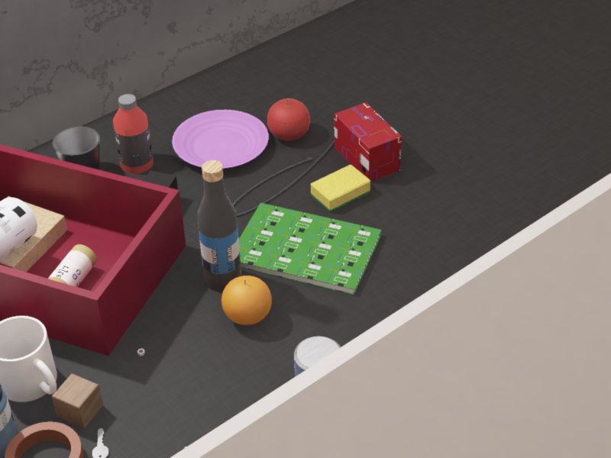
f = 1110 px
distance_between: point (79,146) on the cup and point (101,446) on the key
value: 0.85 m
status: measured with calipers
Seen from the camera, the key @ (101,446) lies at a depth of 2.04 m.
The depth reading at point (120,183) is 2.37 m.
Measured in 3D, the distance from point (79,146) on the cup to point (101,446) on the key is 0.85 m.
